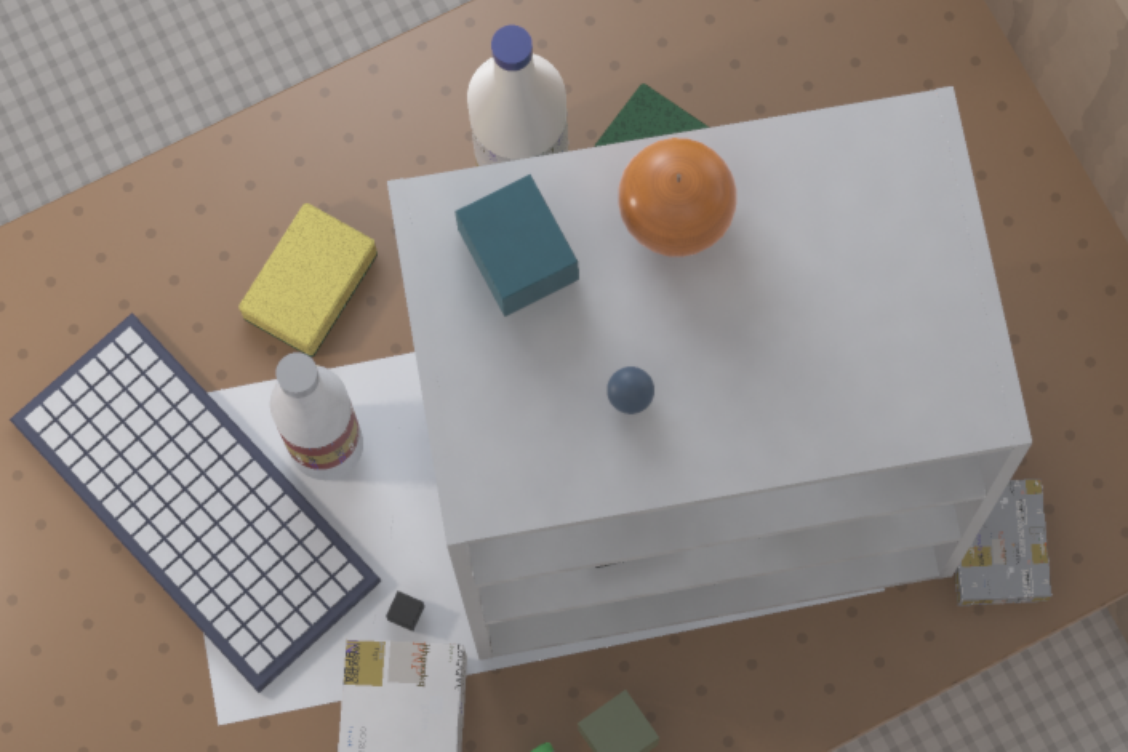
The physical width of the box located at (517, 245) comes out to 0.06 m.
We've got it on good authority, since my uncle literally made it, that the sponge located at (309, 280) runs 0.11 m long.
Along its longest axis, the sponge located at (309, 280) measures 0.11 m.
